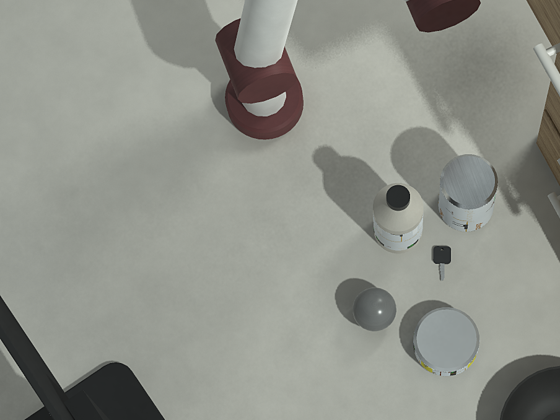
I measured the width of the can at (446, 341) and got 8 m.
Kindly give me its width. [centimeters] That 8 m doesn't fit this picture. I'd estimate 8 cm.
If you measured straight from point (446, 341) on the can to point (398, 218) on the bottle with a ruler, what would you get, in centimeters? 18 cm
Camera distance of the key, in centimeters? 229 cm
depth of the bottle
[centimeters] 218 cm
